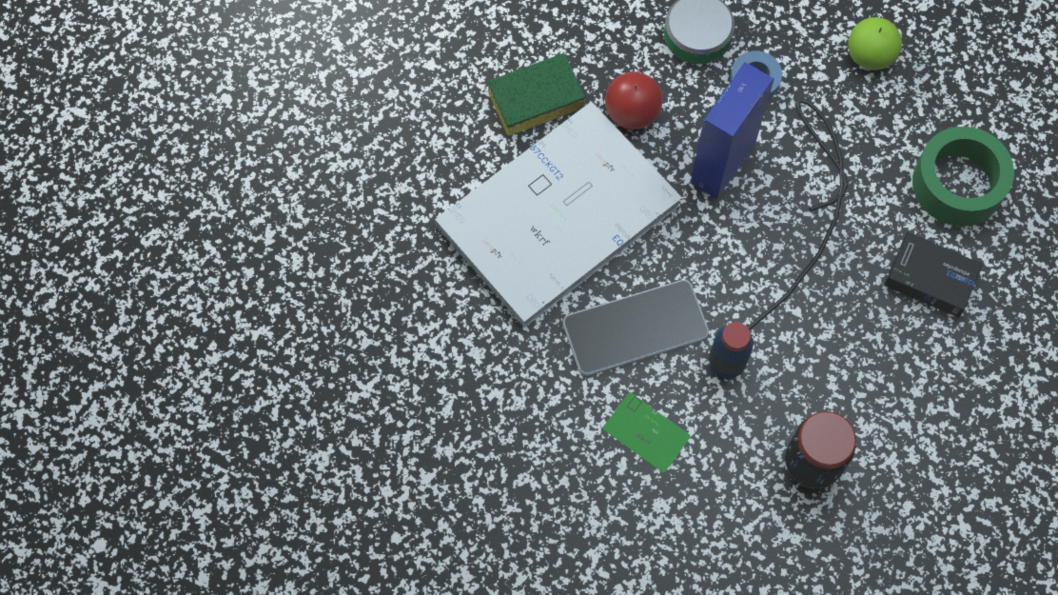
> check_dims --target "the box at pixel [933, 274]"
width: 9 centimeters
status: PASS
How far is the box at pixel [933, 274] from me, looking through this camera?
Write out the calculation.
Physical size ~ 9.0 cm (your figure)
Opposite edges: (895, 259), (972, 291)
Apparent size = sqrt((972 - 895)**2 + (291 - 259)**2) = 83 px
Focal length ~ 1680 px
Distance = focal length * physical size / apparent size = 1680 * 9.0 / 83 = 182.2 cm
